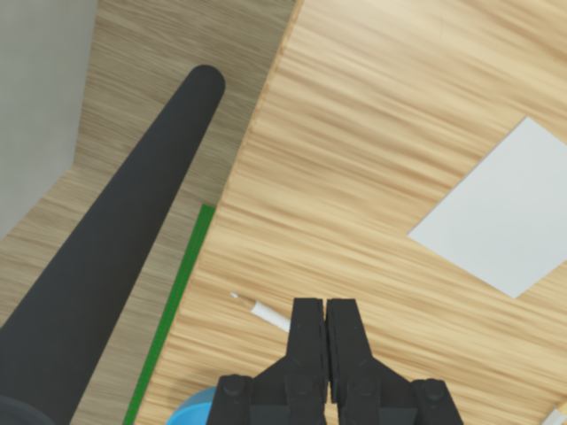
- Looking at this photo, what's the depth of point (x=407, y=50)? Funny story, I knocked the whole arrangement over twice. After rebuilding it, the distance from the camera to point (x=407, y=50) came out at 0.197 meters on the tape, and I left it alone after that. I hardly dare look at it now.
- 0.197 meters.
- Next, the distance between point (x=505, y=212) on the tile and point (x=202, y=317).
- 0.193 meters.
